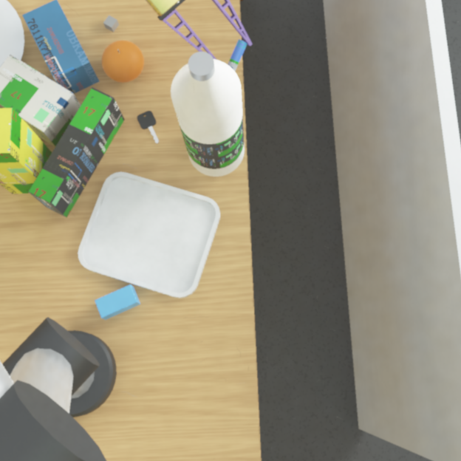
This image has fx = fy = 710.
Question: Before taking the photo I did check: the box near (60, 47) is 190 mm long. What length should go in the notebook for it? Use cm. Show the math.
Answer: Real size = 19.0 cm, as given
No estimate is needed, so the answer is 19.0 cm.
